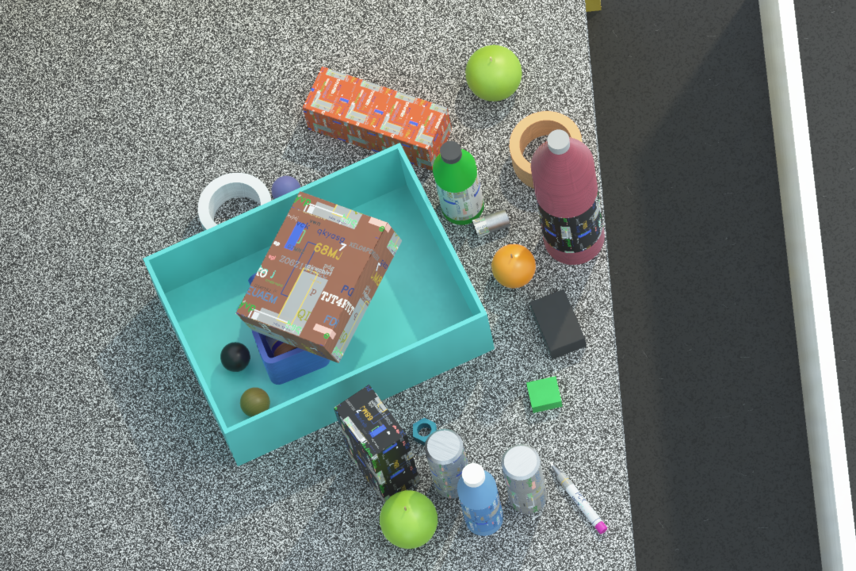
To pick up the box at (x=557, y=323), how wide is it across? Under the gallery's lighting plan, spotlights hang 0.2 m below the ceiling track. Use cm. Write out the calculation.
Depth ≈ 545.8 cm
Edges: (539, 331), (575, 316)
Size in the image = √((575 − 539)² + (331 − 316)²) = 39 px
Focal length ≈ 3860 px
True size = depth × size in the image ÷ focal length = 545.8 × 39 ÷ 3860 = 5.5 cm
